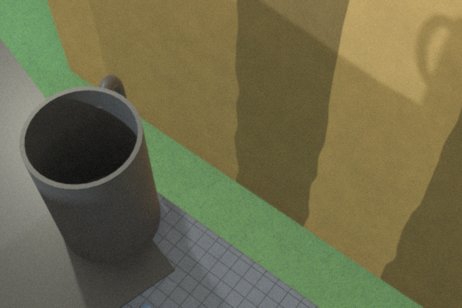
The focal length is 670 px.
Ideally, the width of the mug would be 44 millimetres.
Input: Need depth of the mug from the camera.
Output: 482 millimetres
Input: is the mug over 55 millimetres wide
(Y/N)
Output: Y
